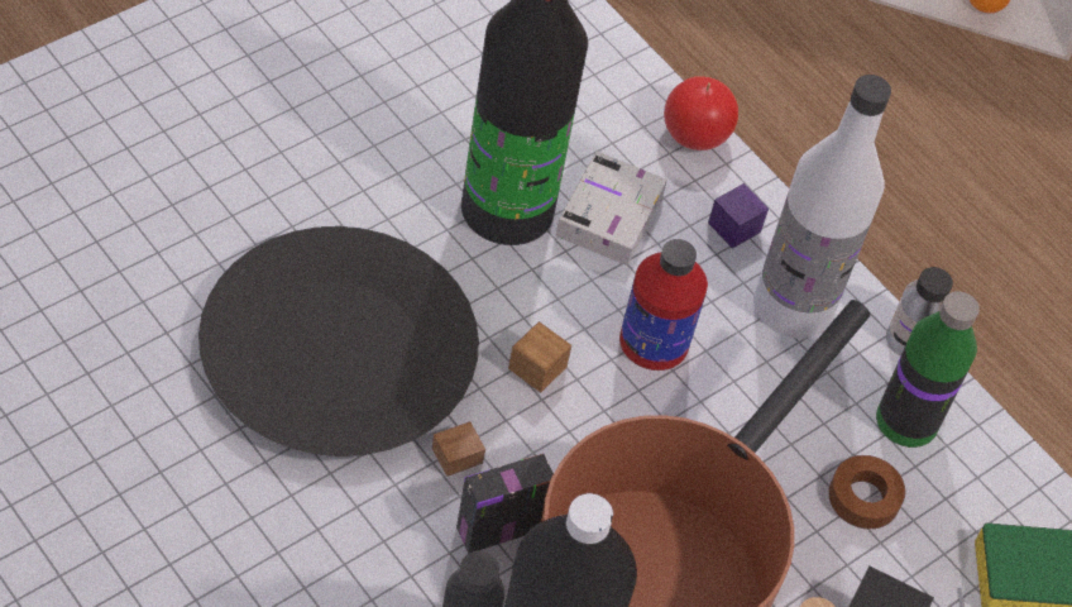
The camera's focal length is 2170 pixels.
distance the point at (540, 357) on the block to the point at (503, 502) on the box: 17 cm
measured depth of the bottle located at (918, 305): 192 cm
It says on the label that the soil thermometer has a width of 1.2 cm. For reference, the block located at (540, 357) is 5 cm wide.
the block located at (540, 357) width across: 5 cm
